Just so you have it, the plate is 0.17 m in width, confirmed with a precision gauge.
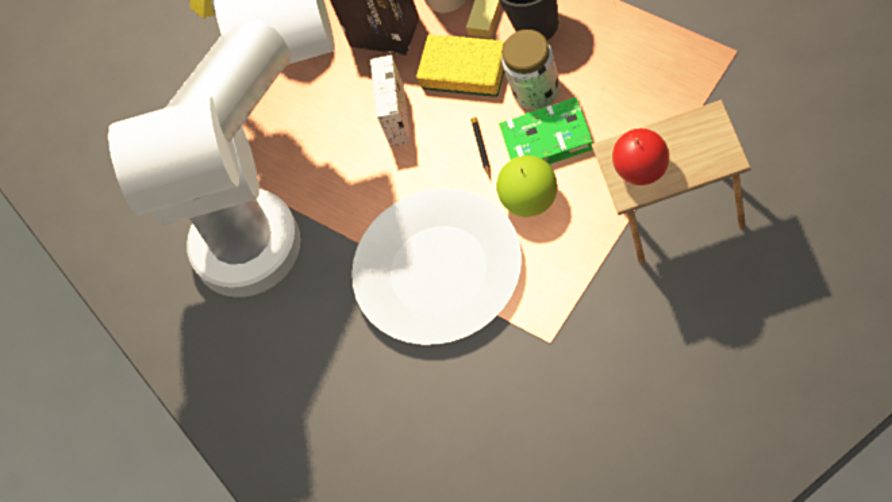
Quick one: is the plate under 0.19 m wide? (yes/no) Yes.
